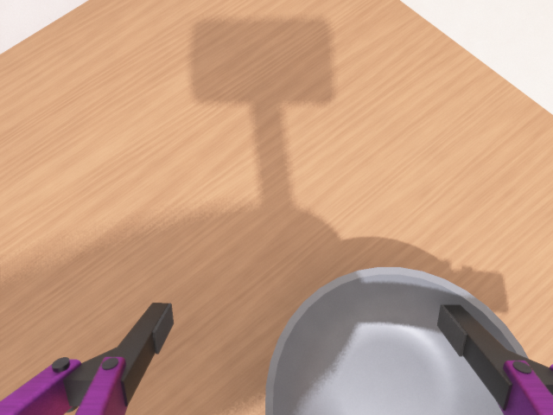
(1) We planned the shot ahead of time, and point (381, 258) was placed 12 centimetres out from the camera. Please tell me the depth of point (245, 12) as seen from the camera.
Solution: 16.5 centimetres
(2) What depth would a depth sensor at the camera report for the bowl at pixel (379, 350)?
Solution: 10.8 centimetres
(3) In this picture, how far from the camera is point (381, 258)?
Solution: 12 centimetres
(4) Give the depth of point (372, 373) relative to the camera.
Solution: 10.6 centimetres
